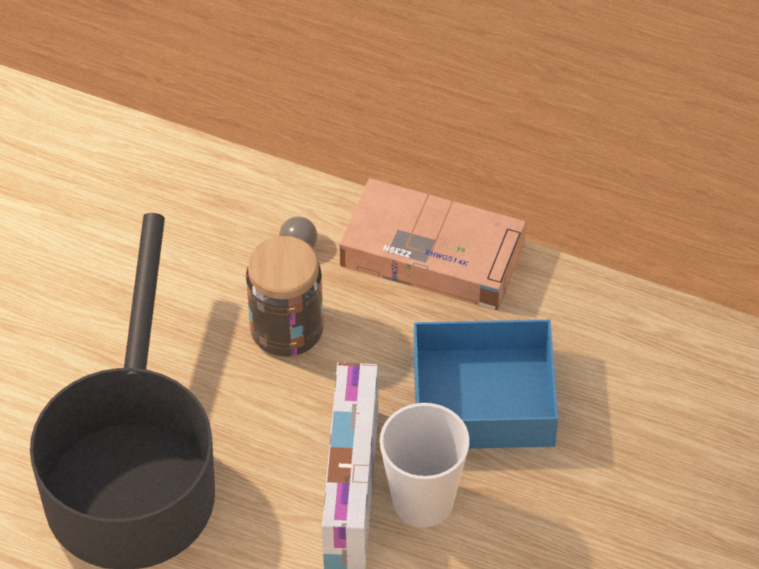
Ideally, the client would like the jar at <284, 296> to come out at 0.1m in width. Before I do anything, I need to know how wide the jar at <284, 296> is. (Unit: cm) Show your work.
Depth ≈ 249.9 cm
Edges: (247, 297), (322, 294)
Span in the image = √((322 − 247)² + (297 − 294)²) = 75 px
Focal length ≈ 2550 px
Real span = depth × span in the image ÷ focal length = 249.9 × 75 ÷ 2550 = 7.3 cm
